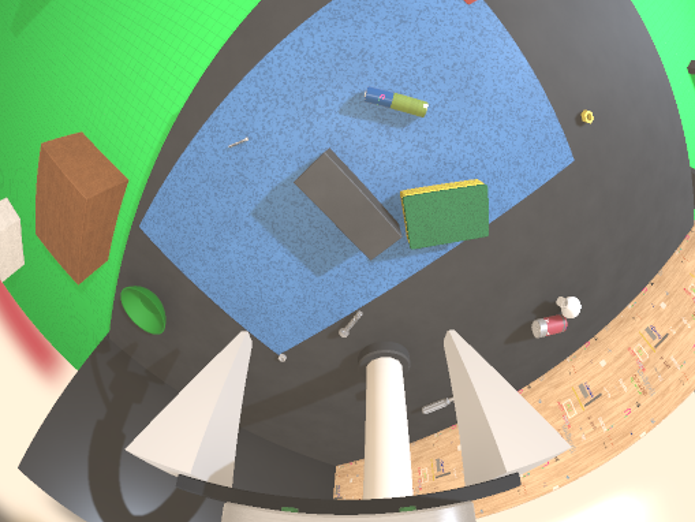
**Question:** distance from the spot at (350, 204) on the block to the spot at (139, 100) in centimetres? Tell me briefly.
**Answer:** Roughly 130 centimeters.

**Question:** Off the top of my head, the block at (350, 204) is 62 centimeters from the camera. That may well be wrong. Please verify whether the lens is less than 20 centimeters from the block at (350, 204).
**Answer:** no

